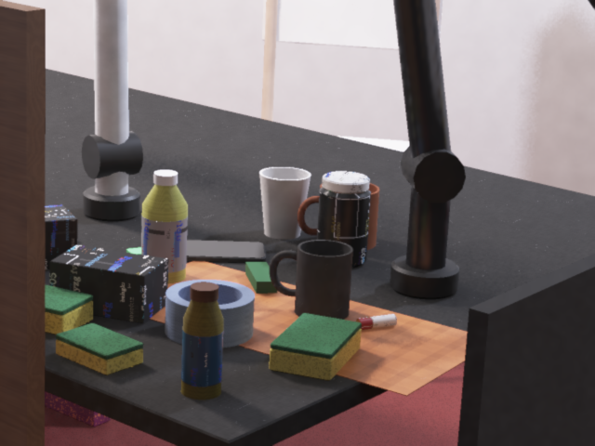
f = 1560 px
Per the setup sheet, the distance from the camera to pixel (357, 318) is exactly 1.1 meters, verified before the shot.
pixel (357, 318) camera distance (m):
1.1
